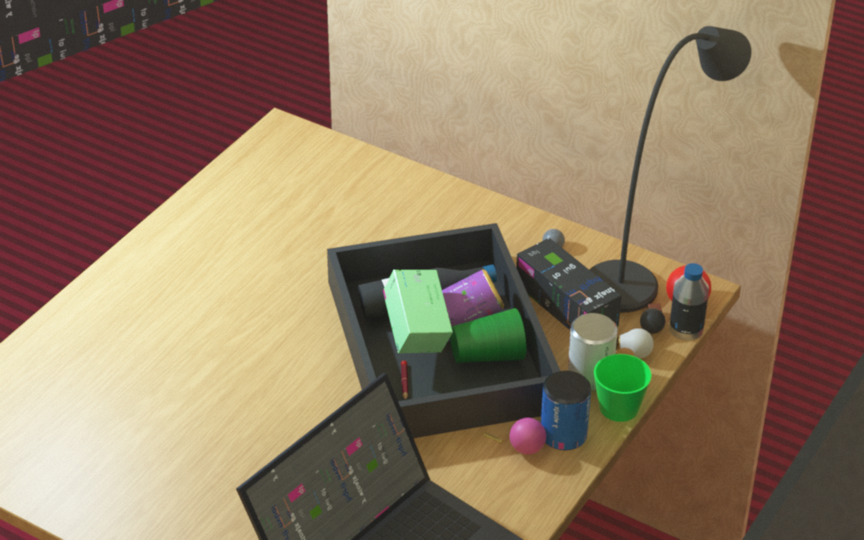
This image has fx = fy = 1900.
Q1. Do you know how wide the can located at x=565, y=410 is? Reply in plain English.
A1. It measures about 0.07 m.

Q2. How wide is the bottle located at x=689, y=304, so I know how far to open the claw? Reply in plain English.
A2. Close to 0.06 m.

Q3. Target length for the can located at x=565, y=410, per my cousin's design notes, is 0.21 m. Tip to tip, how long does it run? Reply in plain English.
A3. close to 0.13 m

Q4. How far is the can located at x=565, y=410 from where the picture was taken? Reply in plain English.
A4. Its depth is about 2.92 m.

